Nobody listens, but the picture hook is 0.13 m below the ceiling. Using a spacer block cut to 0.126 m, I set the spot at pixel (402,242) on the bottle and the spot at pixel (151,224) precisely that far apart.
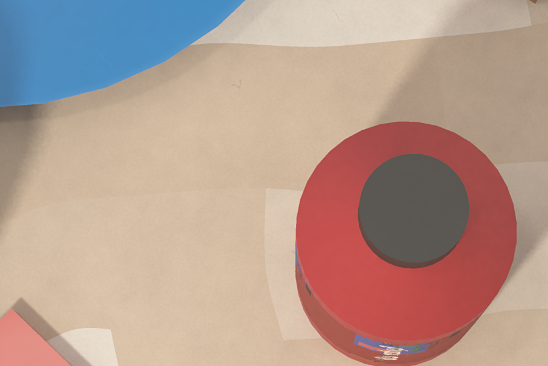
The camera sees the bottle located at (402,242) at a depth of 0.475 m.
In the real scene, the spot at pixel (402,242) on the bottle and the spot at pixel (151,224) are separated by 0.126 m, point to point.
